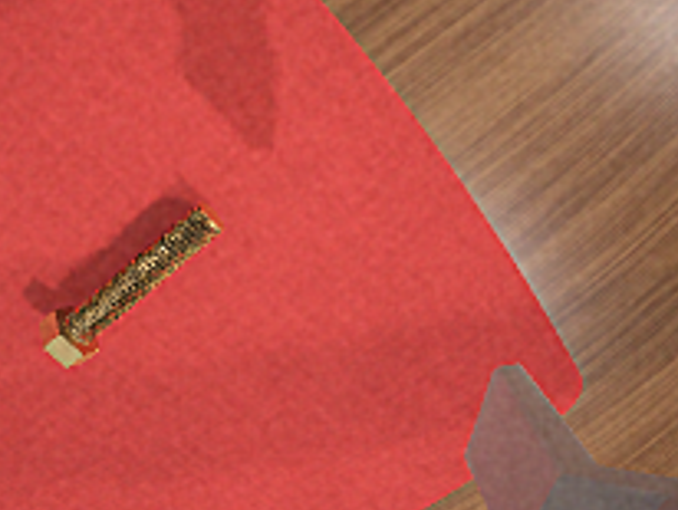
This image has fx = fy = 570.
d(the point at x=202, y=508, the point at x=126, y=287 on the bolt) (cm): 10.7
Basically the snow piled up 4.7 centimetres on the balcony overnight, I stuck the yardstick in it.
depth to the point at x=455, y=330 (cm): 18.1
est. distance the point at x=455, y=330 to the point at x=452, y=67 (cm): 8.2
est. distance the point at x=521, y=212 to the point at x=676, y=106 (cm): 6.9
